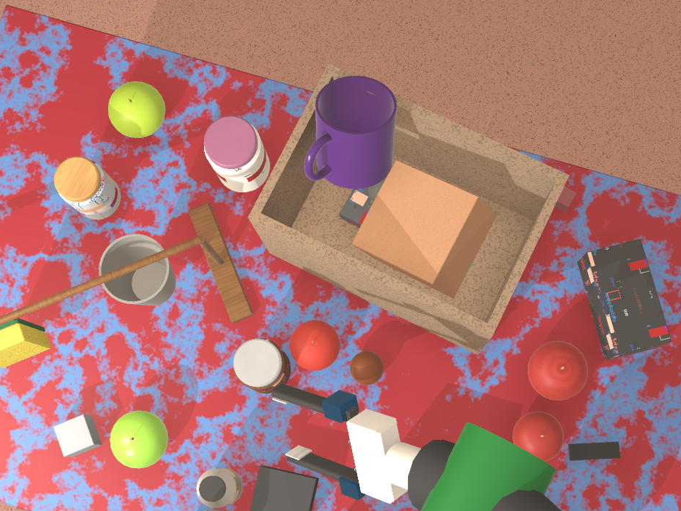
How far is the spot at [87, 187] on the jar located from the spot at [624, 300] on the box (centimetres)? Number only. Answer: 67
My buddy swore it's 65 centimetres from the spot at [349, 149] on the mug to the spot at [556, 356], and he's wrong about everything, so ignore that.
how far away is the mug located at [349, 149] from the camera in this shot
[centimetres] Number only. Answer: 122
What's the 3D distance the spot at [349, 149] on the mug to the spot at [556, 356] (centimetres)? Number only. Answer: 37
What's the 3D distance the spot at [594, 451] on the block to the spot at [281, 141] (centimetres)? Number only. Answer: 57
